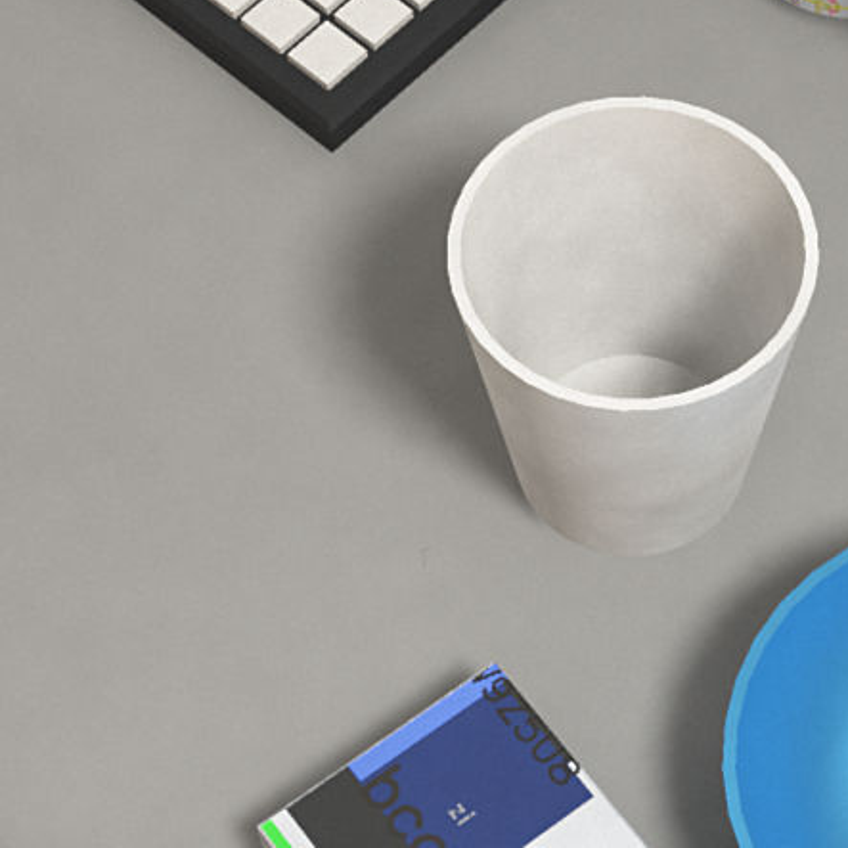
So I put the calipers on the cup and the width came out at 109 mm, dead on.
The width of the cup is 109 mm.
